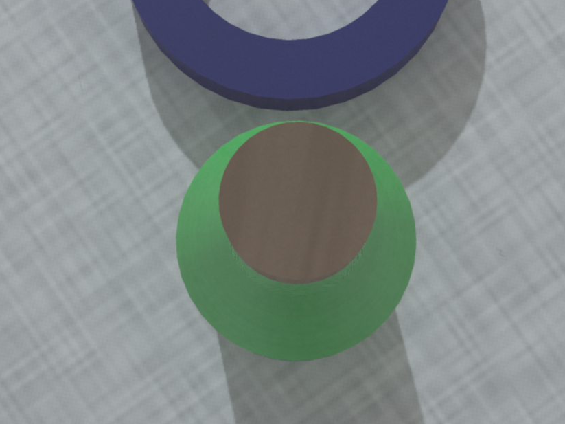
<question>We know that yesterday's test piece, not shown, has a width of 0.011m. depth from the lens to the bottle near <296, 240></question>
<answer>0.288m</answer>
